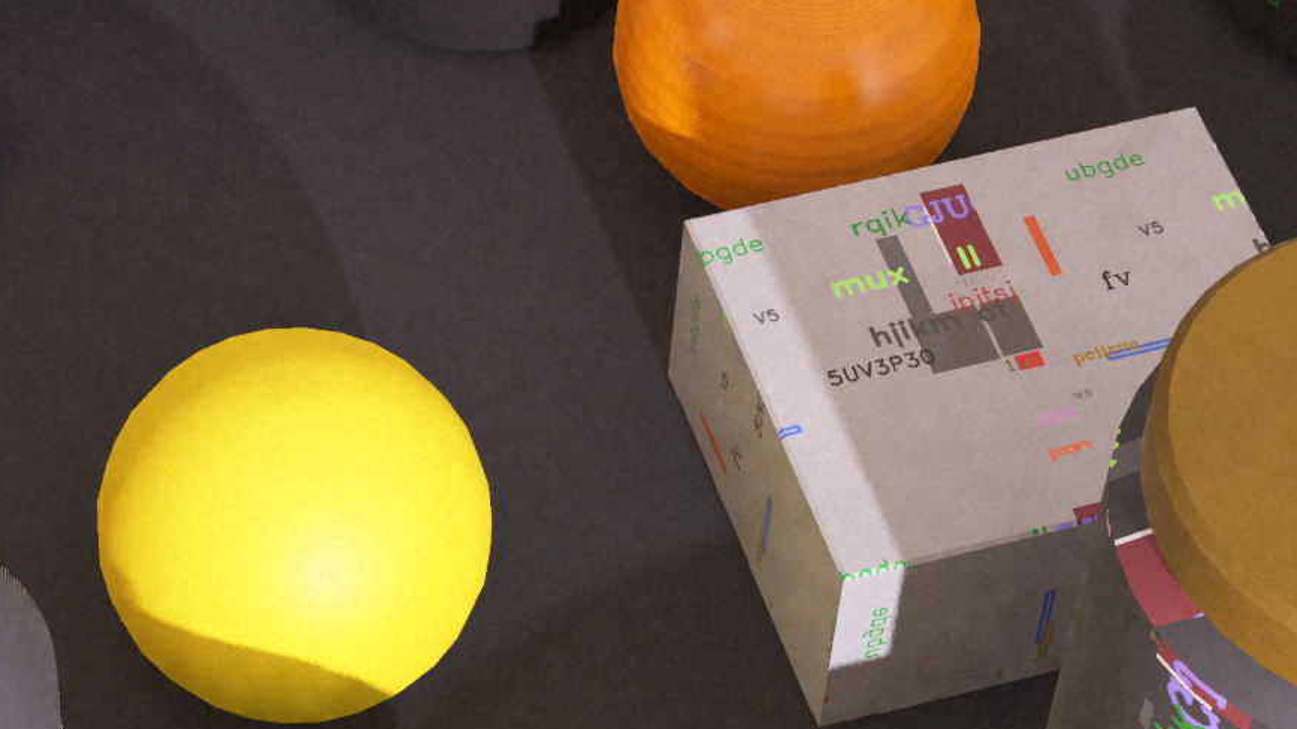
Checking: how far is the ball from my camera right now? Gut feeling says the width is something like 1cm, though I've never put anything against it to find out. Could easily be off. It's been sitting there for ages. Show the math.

Physical size ≈ 6.6 cm
Opposite edges: (155, 386), (434, 665)
Apparent size = √((434 − 155)² + (665 − 386)²) = 395 px
Focal length ≈ 4440 px
Distance from the camera = focal length × physical size ÷ apparent size = 4440 × 6.6 ÷ 395 = 74.2 cm
